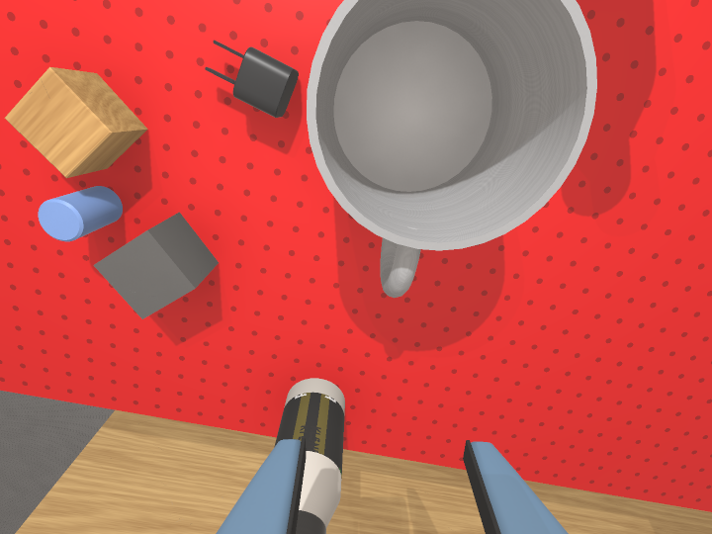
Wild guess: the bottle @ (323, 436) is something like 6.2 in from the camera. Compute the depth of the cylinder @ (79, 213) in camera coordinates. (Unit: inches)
Approx. 7.7 in.
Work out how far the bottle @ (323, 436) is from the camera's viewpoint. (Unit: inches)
Approx. 9.1 in.
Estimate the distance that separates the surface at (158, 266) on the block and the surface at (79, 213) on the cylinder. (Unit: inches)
Approx. 1.8 in.
